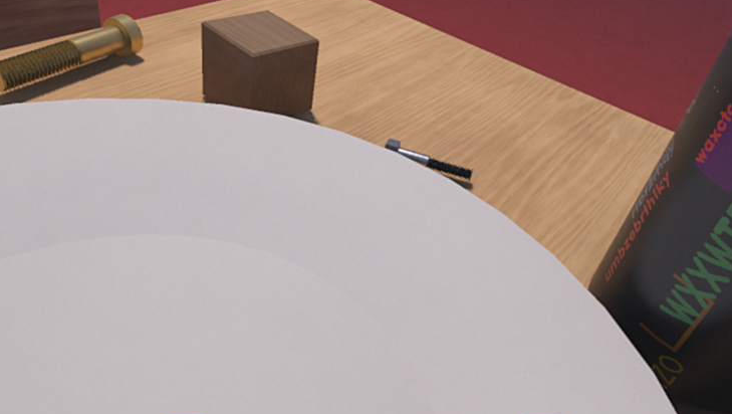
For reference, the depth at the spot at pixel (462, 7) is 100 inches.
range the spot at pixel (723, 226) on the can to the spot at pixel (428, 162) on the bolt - 4.8 inches.
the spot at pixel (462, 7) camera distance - 100 inches.
